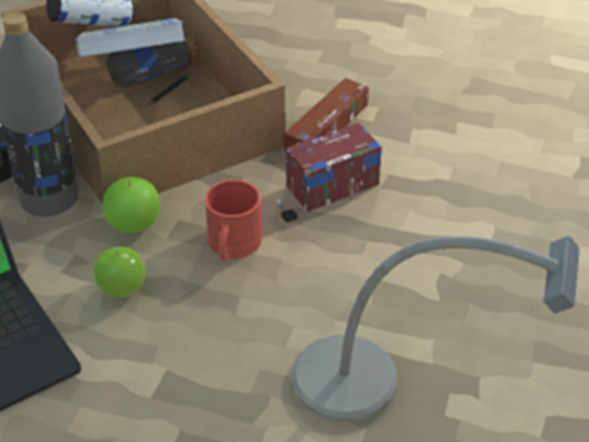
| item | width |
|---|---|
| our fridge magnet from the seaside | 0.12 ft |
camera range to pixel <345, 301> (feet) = 5
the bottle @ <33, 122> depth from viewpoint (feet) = 5
